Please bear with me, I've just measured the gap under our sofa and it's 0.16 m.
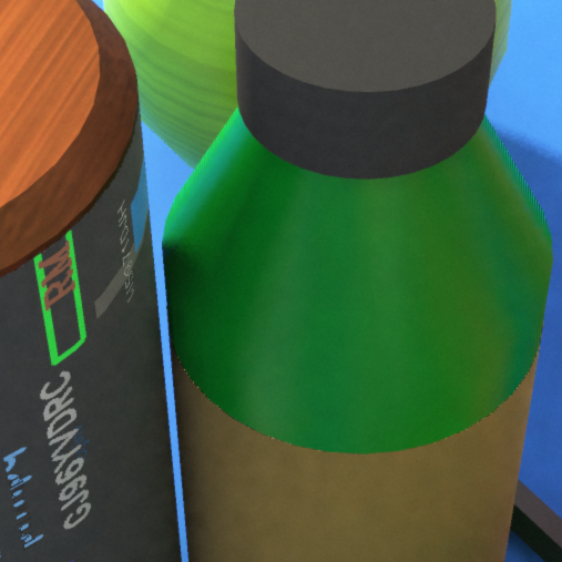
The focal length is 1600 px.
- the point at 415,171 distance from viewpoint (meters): 0.183
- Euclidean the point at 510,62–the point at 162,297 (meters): 0.106
